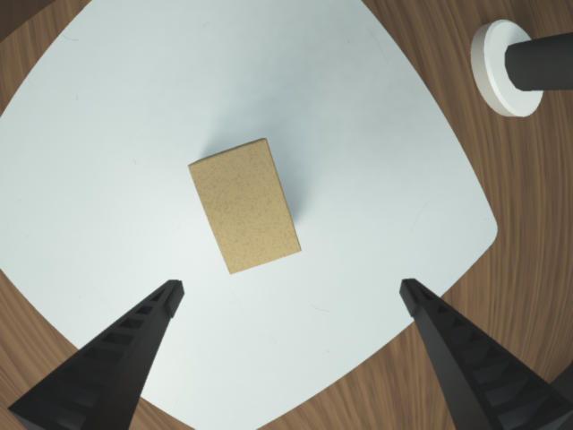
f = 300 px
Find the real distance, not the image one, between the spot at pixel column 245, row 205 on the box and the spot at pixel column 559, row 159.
Roughly 34.8 cm.
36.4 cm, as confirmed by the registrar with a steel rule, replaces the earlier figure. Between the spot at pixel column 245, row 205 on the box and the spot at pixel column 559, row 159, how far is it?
36.4 cm.
